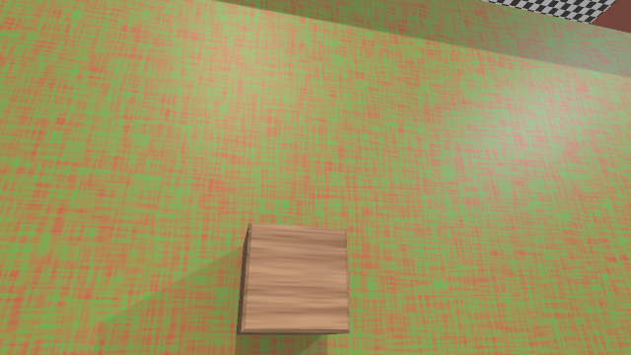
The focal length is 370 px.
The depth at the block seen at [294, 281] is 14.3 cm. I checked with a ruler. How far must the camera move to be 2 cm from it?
12.3 cm
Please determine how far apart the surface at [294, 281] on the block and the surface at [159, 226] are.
7.7 cm
